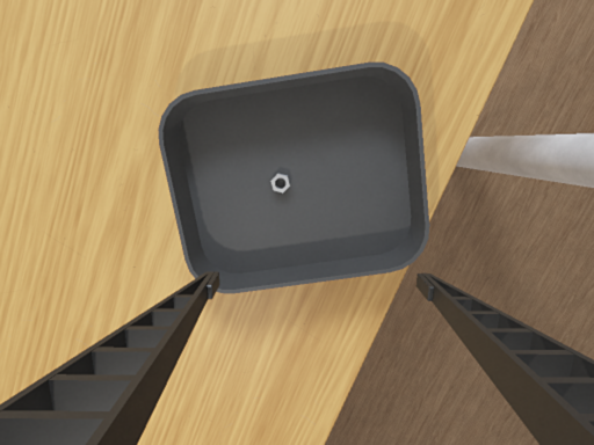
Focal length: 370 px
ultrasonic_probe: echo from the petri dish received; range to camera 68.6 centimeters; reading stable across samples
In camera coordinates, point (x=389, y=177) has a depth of 42.5 centimeters.
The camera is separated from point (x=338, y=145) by 41.8 centimeters.
